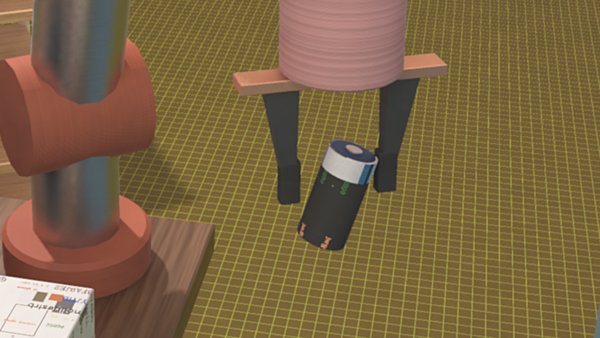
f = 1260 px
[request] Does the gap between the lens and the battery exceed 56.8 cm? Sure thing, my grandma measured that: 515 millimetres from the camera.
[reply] No.
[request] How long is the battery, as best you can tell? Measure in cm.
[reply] 4.5 cm end to end.
